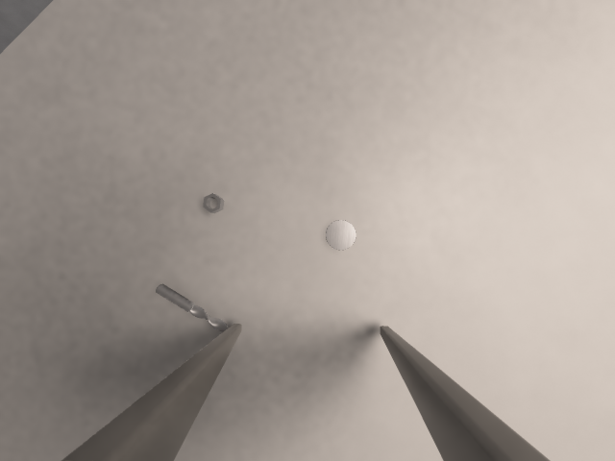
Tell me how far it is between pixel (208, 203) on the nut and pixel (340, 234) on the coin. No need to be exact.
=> That's roughly 4 in.
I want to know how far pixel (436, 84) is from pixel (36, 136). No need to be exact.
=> approx 12 in
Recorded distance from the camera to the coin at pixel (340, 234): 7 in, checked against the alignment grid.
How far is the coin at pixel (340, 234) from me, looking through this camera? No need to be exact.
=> 7 in from the camera.
